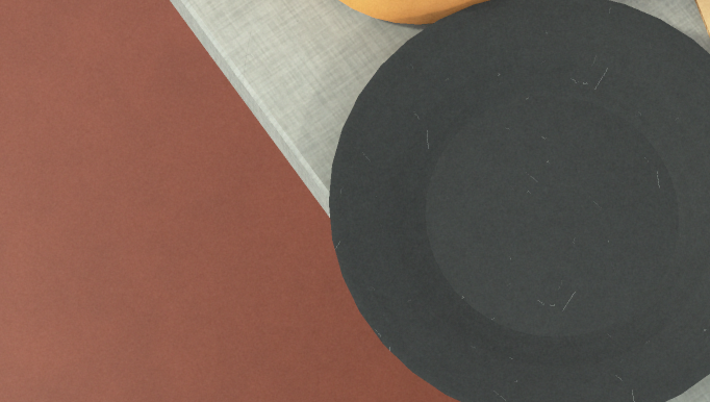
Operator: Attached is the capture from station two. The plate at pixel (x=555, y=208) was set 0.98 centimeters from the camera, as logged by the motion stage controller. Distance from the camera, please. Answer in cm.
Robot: Roughly 82.3 centimeters. The 0.98 centimeters figure must have the wrong number or unit.
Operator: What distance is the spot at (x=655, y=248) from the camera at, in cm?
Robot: 81.8 centimeters
